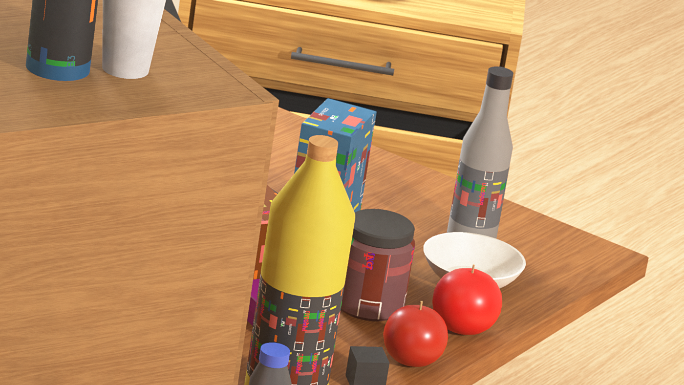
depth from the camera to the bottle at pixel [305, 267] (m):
3.06
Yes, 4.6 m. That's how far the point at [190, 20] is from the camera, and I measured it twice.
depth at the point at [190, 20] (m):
4.6
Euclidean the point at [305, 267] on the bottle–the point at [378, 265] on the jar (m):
0.3
